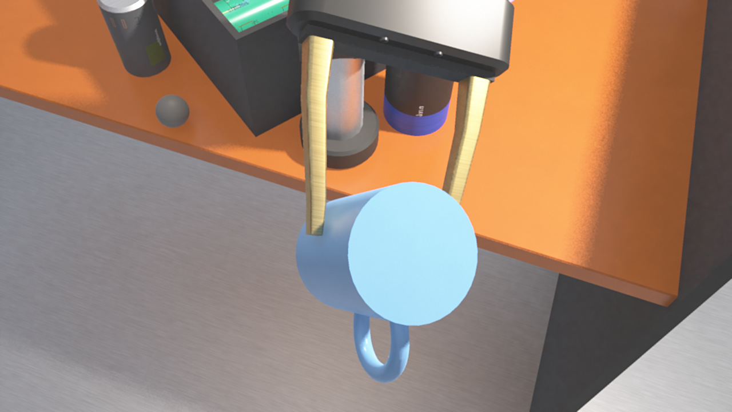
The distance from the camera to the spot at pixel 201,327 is 60 inches.
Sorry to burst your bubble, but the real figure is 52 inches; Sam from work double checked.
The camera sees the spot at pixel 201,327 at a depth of 52 inches.
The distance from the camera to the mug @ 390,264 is 11 inches.
